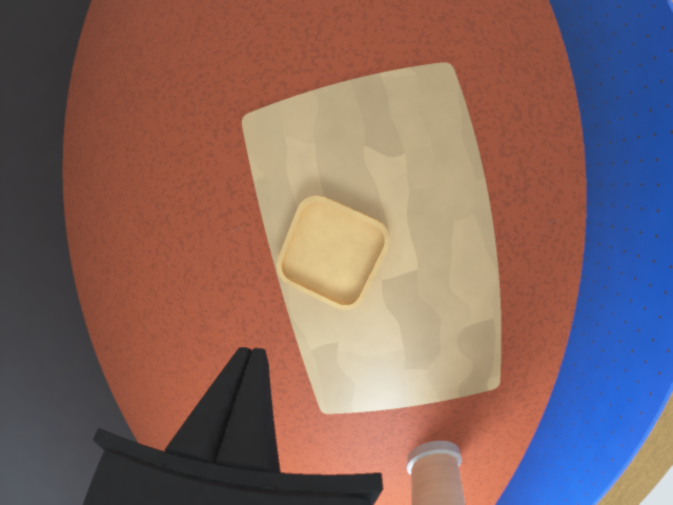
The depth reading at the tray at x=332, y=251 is 31.8 centimeters.
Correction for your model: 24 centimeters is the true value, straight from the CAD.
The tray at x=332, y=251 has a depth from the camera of 24 centimeters.
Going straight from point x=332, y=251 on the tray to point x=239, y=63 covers 20.9 centimeters.
